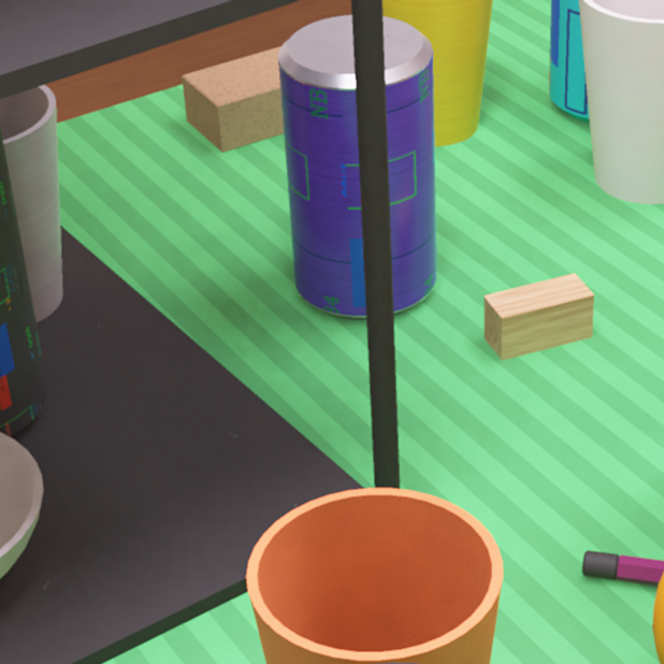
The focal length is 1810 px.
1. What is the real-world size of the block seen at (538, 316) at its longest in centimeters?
4.9 centimetres.
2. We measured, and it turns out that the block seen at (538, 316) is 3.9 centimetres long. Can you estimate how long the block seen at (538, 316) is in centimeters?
3.9 centimetres.
